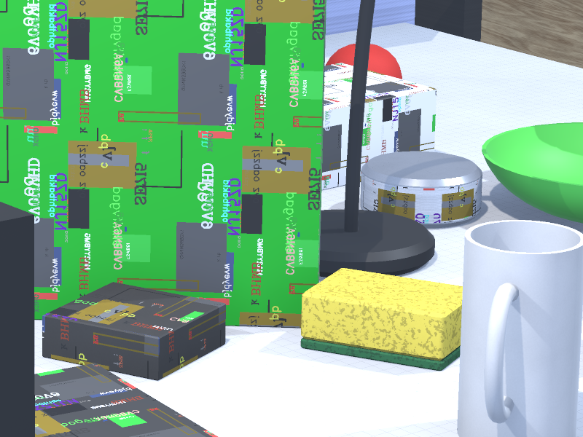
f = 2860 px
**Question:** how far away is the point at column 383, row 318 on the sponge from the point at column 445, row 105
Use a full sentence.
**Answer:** The Euclidean distance from the point at column 383, row 318 on the sponge to the point at column 445, row 105 measures 0.65 m.

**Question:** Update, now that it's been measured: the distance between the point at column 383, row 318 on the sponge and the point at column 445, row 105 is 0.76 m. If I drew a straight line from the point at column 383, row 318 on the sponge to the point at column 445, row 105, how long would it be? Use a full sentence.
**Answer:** In the real scene, the point at column 383, row 318 on the sponge and the point at column 445, row 105 are separated by 0.76 m, point to point.

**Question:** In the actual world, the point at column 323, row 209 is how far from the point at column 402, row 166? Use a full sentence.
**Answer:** The straight-line distance between the point at column 323, row 209 and the point at column 402, row 166 is 0.08 m.

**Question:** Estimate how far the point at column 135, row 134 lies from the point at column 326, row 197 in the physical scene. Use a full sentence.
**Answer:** A straight line from the point at column 326, row 197 to the point at column 135, row 134 would be 0.4 m long.

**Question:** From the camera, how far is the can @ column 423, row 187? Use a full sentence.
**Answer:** In camera coordinates, the can @ column 423, row 187 has a depth of 2.3 m.

